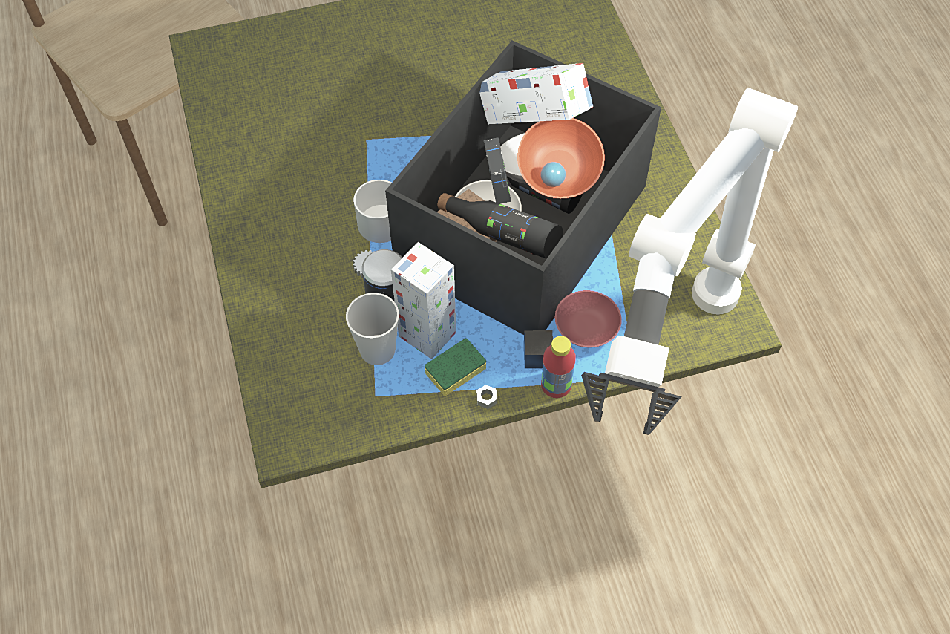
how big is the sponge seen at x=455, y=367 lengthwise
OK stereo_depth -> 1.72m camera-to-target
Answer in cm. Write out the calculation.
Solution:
Depth ≈ 172.0 cm (given)
Opposite edges: (432, 381), (478, 351)
Span in the image = √((478 − 432)² + (381 − 351)²) = 55 px
Focal length ≈ 1130 px
True span = depth × span in the image / focal length = 172.0 × 55 / 1130 = 8.4 cm
